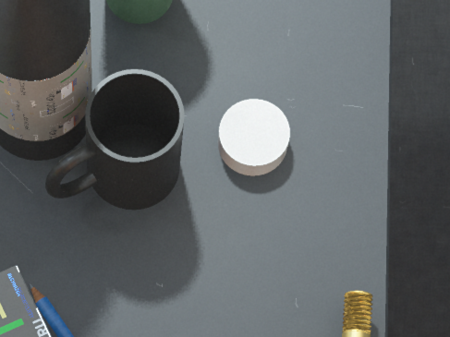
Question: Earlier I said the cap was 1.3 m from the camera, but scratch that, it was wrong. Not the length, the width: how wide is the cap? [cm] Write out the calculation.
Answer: Distance from the camera ≈ 154.6 cm
Endpoints: (219, 131), (288, 143)
Size in pixels = √((288 − 219)² + (143 − 131)²) = 70 px
Focal length ≈ 2230 px
Real size = distance from the camera × size in pixels / focal length = 154.6 × 70 / 2230 = 4.9 cm
